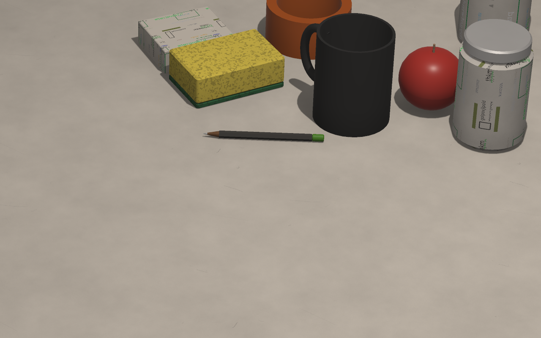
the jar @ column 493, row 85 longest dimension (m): 0.14
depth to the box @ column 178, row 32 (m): 2.41
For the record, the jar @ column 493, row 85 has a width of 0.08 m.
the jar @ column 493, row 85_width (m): 0.08
